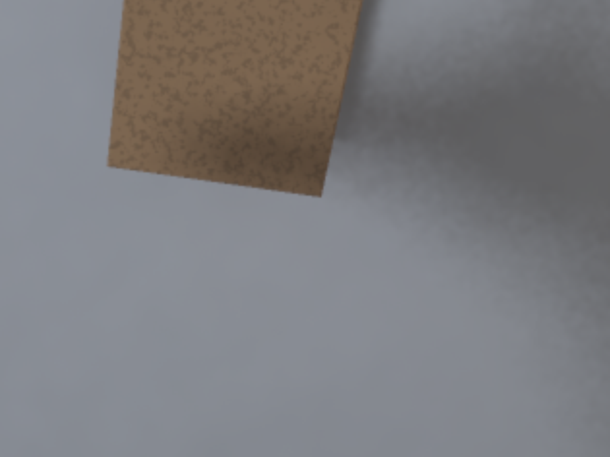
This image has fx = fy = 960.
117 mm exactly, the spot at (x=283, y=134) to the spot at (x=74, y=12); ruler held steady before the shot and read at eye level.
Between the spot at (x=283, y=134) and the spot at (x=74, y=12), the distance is 117 mm.
